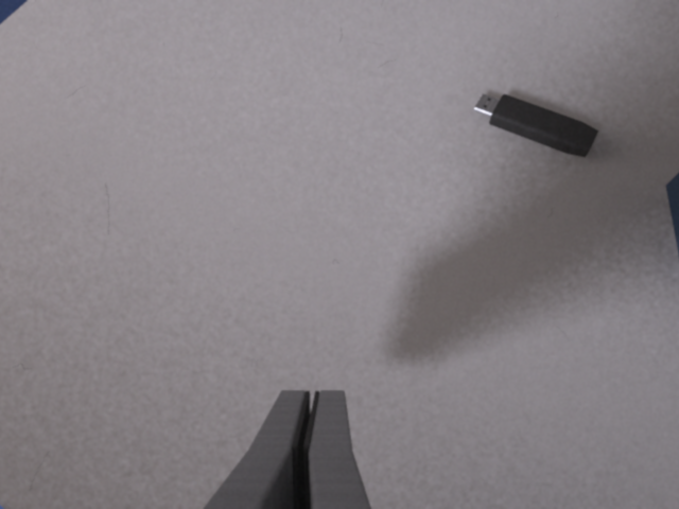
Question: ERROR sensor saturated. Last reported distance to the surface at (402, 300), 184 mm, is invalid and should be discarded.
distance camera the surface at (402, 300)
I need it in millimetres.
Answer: Somewhere near 146mm.

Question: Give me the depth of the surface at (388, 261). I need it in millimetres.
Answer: Maybe 152mm.

